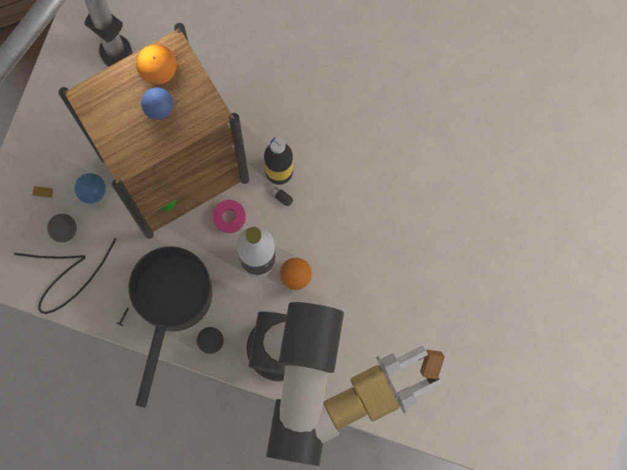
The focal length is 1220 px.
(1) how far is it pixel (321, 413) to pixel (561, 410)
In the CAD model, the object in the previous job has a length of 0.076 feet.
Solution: 1.9 feet
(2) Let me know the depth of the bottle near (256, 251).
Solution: 7.9 feet
